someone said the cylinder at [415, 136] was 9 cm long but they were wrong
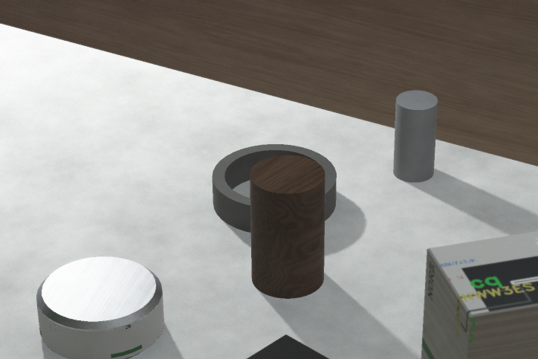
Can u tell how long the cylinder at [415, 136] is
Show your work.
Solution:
Distance ≈ 127.9 cm
Endpoints: (413, 182), (417, 91)
Apparent size = √((417 - 413)² + (182 - 91)²) = 91 px
Focal length ≈ 1650 px
Actual size = distance × apparent size / focal length = 127.9 × 91 / 1650 = 7.1 cm
